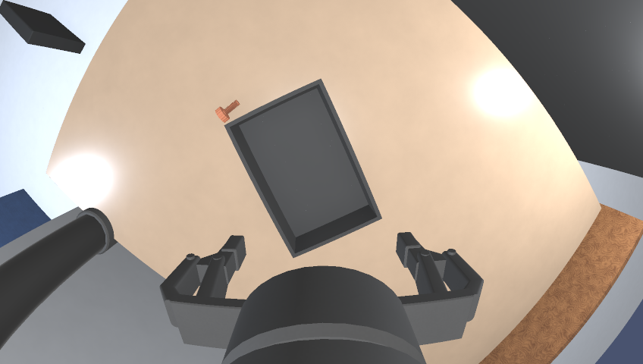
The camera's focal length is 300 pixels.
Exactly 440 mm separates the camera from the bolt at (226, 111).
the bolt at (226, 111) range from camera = 440 mm
